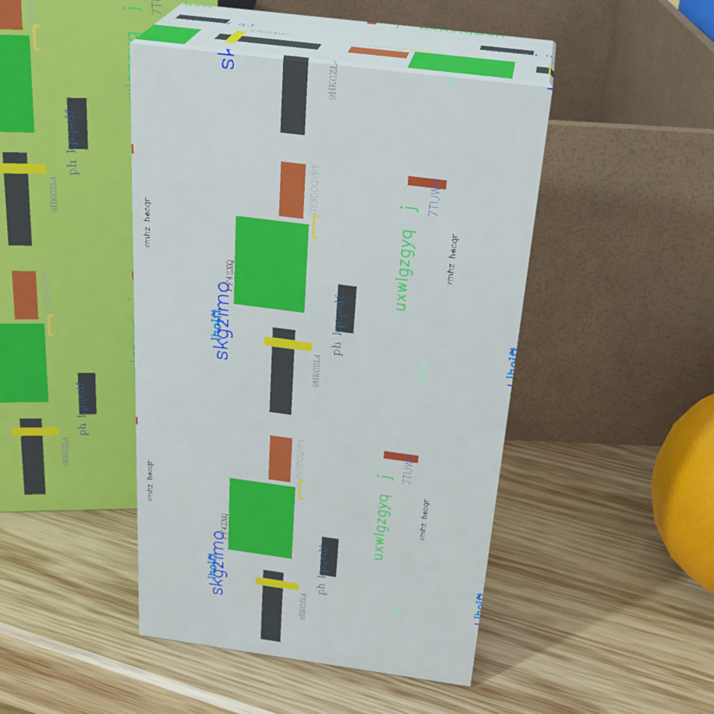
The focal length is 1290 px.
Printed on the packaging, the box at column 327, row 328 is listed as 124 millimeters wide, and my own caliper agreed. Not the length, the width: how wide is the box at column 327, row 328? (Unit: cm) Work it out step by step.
True span ~ 12.4 cm, as given
So the width is 12.4 cm.
